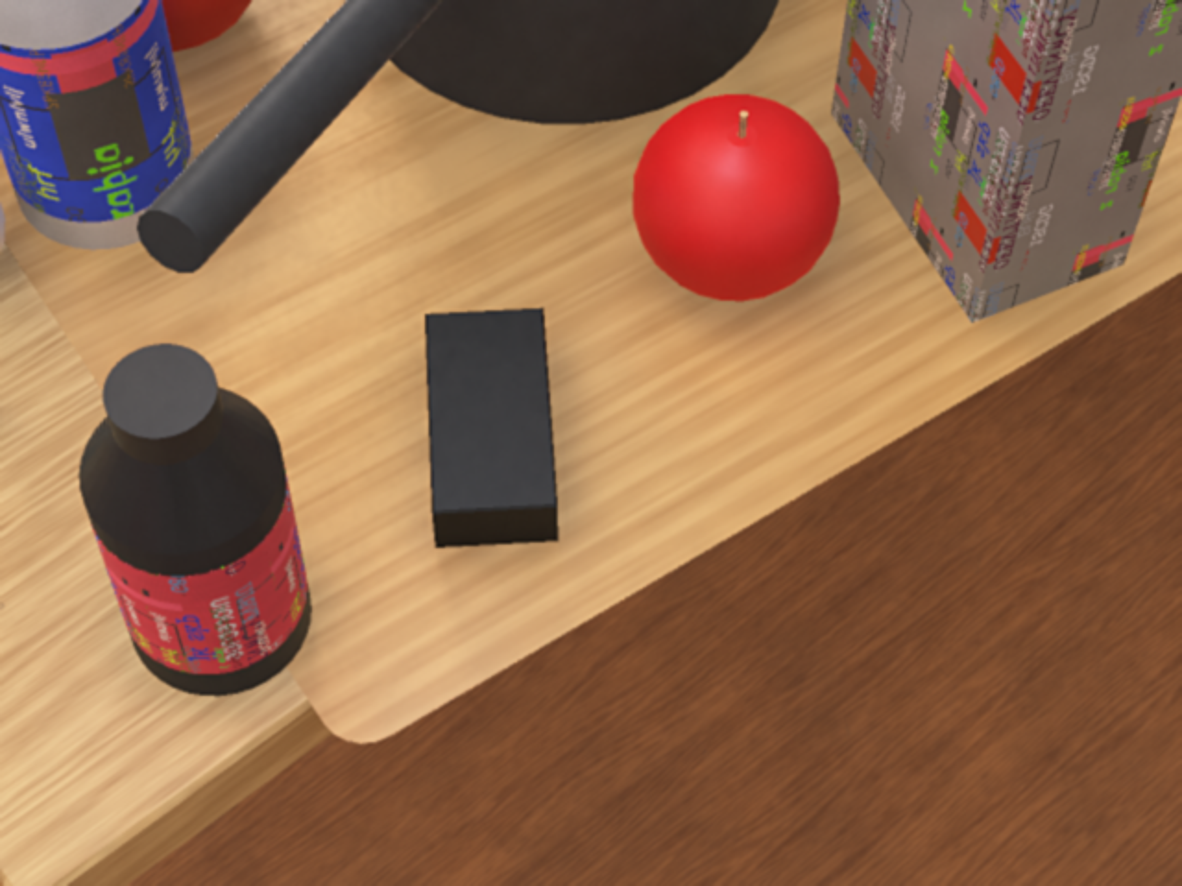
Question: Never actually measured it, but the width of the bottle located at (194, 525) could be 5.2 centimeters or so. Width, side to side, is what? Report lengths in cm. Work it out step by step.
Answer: Depth ≈ 62.5 cm
Endpoints: (99, 550), (289, 487)
Span in the image = √((289 - 99)² + (550 - 487)²) = 200 px
Focal length ≈ 2260 px
Physical span = depth · span in the image / focal length = 62.5 · 200 / 2260 = 5.5 cm
